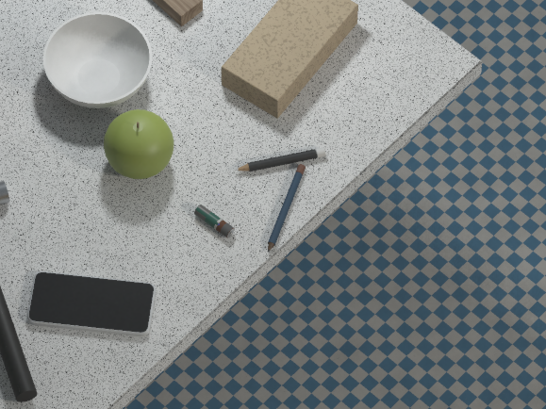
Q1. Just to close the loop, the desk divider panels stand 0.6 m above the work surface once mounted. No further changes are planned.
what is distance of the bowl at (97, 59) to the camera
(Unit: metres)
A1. 4 m

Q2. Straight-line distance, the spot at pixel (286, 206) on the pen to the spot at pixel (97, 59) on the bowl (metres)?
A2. 0.3 m

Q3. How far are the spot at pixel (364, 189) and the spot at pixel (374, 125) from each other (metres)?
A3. 0.7 m

